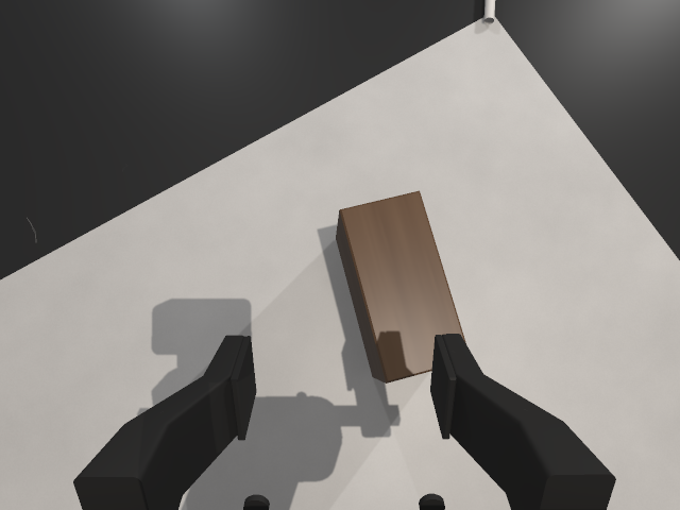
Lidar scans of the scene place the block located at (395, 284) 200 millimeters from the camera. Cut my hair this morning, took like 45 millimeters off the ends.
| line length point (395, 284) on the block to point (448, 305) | 24 millimeters |
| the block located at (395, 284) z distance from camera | 200 millimeters |
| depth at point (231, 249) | 255 millimeters |
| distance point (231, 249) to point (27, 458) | 140 millimeters |
